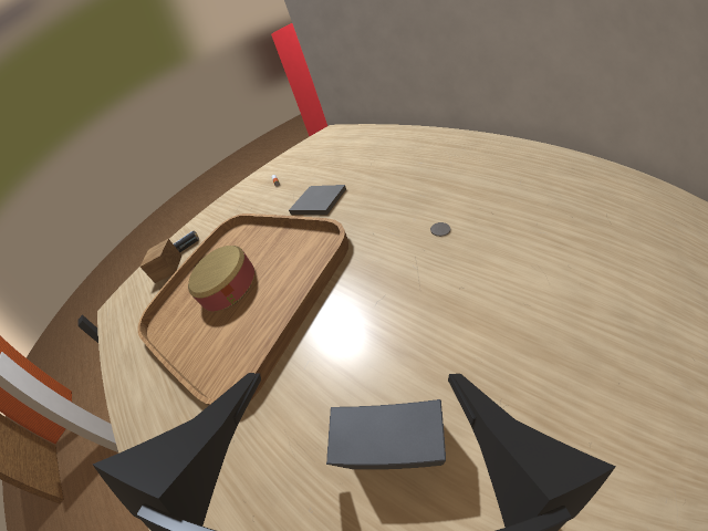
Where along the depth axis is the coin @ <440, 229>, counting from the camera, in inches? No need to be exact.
12 in
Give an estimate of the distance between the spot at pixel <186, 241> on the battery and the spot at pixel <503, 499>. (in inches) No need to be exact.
21 in
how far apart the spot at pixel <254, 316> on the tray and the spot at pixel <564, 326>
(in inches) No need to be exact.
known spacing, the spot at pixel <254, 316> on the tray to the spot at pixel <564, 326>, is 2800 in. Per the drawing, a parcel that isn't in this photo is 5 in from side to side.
Roughly 12 in. The 2800 in figure must have the wrong number or unit.
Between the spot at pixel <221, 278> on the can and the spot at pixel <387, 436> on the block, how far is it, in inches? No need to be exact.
9 in
